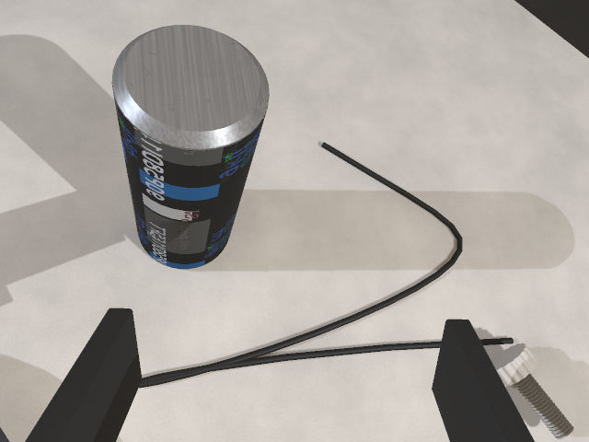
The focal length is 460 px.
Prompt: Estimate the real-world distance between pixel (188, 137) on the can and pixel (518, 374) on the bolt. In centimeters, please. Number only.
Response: 22.5

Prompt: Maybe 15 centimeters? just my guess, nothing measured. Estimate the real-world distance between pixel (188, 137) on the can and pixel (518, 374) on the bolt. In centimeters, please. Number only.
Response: 22.5

